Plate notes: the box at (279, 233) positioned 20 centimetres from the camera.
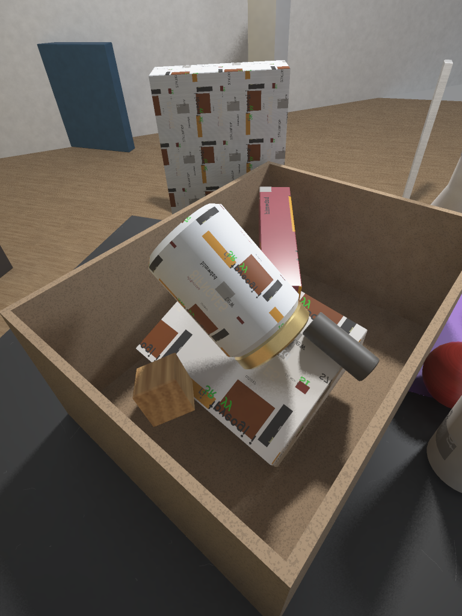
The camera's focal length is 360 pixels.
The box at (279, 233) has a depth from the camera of 20 centimetres.
